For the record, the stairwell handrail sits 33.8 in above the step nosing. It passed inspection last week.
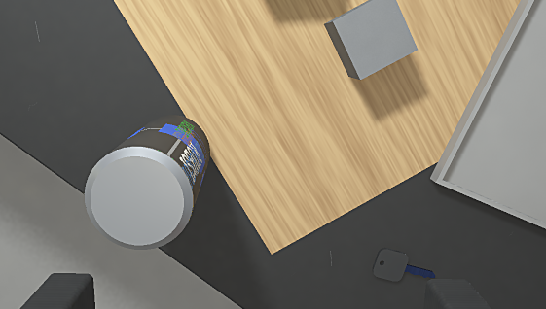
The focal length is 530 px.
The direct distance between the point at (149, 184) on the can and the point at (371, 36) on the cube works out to 6.8 in.
